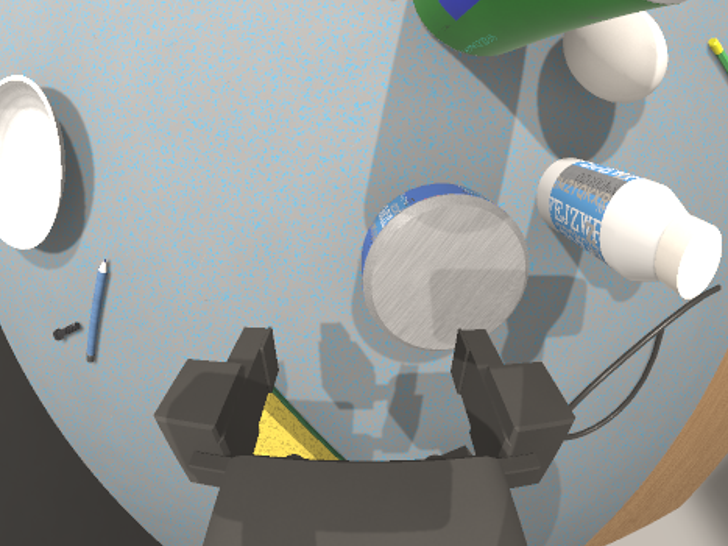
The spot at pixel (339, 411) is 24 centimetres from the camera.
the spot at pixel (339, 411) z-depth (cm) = 24
